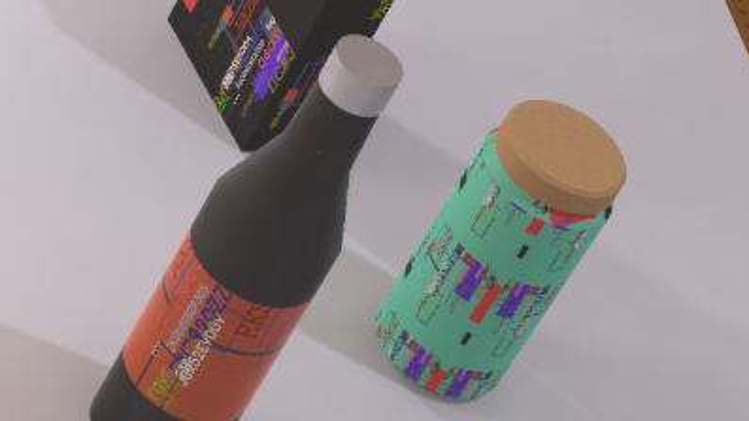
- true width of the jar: 0.07m
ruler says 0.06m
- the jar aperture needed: 0.06m
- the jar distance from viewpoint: 1.48m
